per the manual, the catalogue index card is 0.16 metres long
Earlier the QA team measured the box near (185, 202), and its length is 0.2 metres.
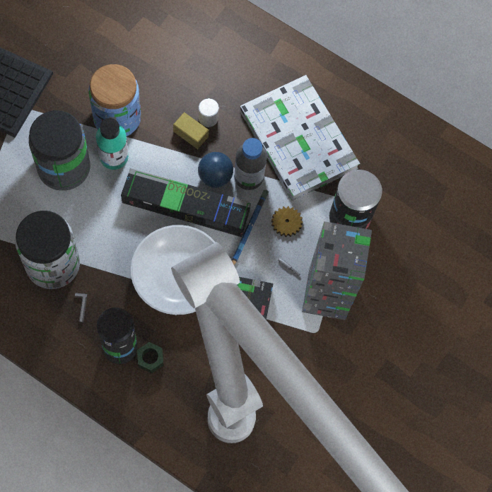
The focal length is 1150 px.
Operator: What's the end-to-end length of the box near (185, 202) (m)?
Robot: 0.2 metres
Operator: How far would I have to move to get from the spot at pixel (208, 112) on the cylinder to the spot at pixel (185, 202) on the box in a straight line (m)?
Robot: 0.16 metres
